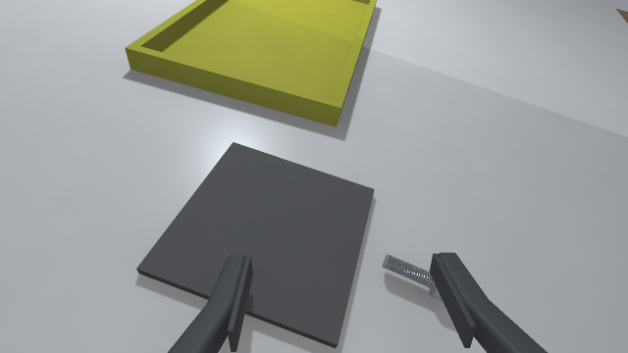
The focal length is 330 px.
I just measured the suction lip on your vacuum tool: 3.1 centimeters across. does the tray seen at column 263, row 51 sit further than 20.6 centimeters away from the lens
Yes.
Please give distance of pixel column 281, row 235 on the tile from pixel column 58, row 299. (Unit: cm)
10.2 centimeters
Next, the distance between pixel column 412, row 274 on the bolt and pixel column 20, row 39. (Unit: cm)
Estimated: 34.7 centimeters.
